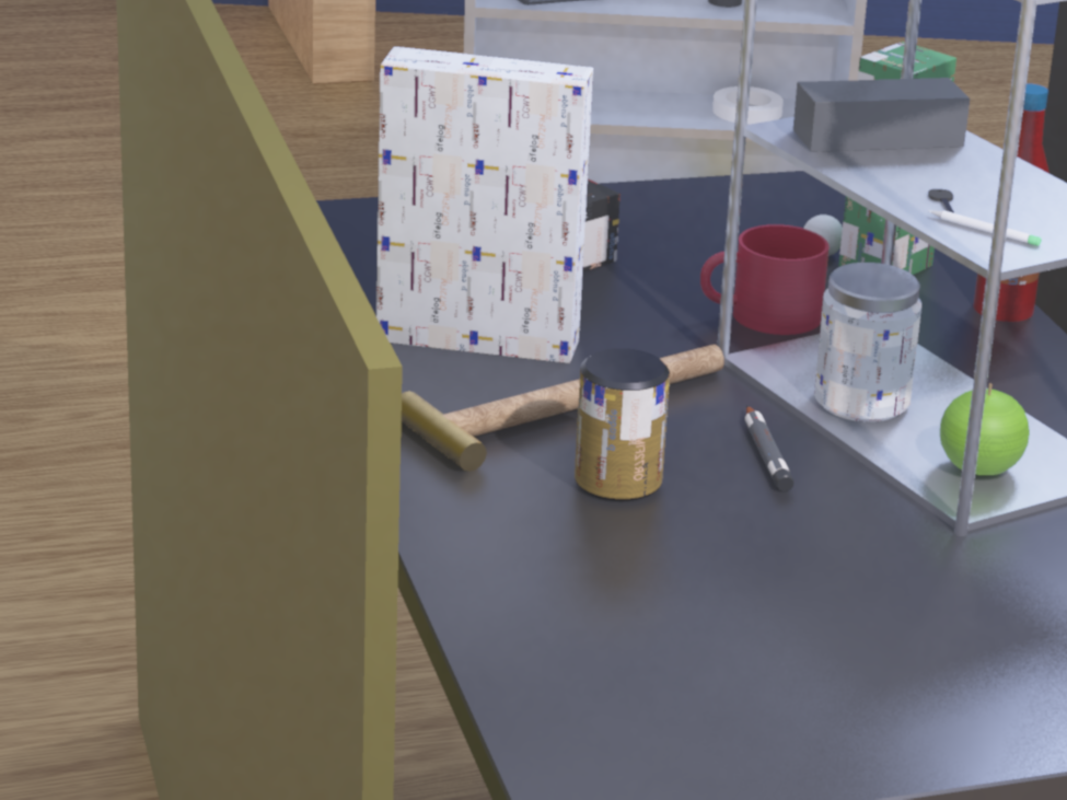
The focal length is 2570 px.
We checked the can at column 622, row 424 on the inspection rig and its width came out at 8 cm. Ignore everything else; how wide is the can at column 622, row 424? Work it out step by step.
Physical size ≈ 8.0 cm (from the question)
Answer: 8.0 cm
